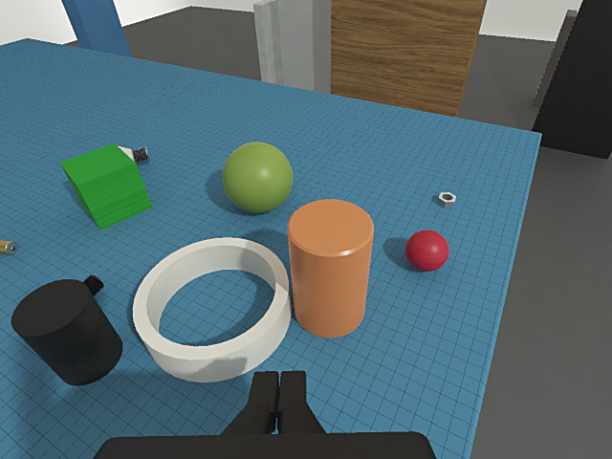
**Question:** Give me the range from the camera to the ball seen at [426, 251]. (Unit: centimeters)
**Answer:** 24.2

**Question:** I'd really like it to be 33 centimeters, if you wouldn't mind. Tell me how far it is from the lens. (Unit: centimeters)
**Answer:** 24.2

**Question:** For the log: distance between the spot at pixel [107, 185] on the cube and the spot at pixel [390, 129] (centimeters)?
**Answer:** 29

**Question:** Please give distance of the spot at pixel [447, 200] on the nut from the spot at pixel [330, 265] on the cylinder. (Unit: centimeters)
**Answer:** 17

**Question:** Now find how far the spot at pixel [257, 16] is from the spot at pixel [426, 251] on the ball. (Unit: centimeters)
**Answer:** 200.5

